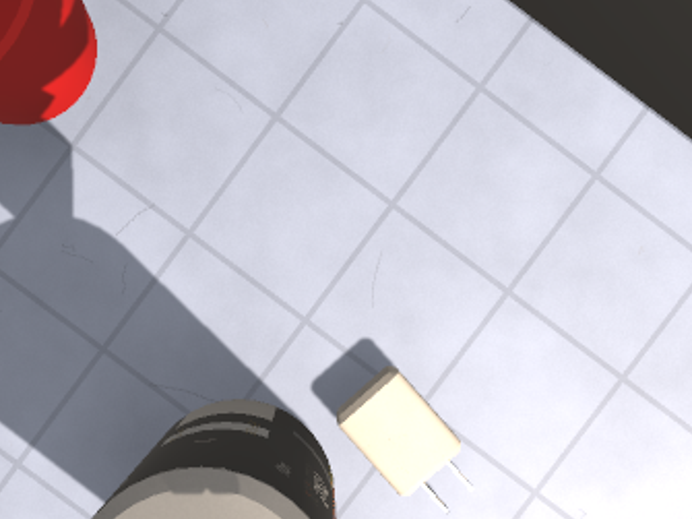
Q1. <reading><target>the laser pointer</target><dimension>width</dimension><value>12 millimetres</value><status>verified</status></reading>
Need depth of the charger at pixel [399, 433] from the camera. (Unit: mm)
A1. 294 millimetres

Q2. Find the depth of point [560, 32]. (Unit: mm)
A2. 818 millimetres

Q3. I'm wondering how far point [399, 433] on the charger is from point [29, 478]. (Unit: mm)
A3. 147 millimetres

